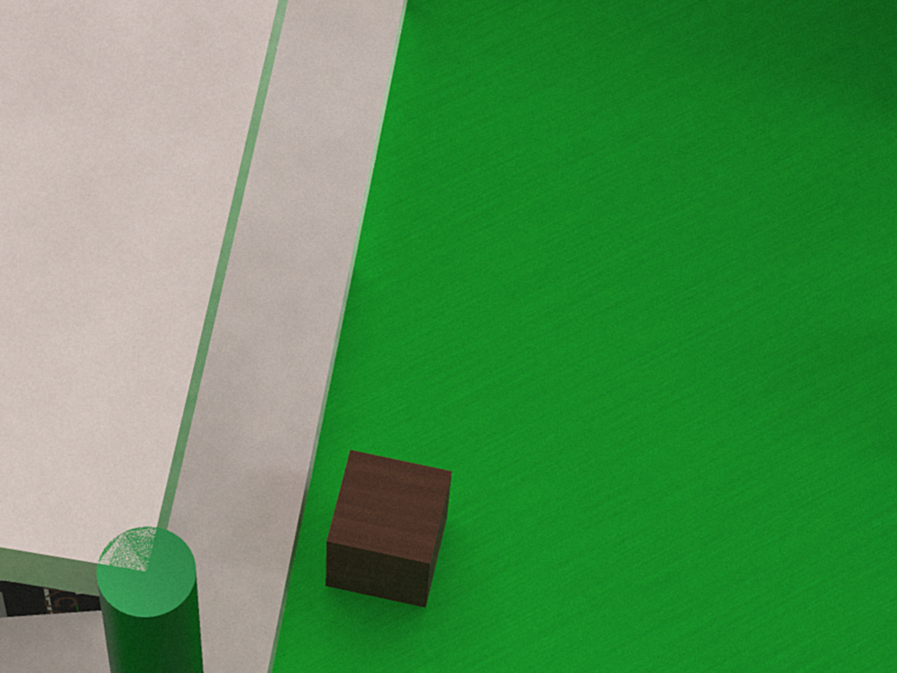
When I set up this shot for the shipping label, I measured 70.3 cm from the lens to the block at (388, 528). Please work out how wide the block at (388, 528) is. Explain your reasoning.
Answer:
Distance ≈ 70.3 cm (given)
Opposite edges: (332, 516), (441, 540)
Size in pixels = √((441 − 332)² + (540 − 516)²) = 112 px
Focal length ≈ 2800 px
Real size = distance × size in pixels ÷ focal length = 70.3 × 112 ÷ 2800 = 2.8 cm
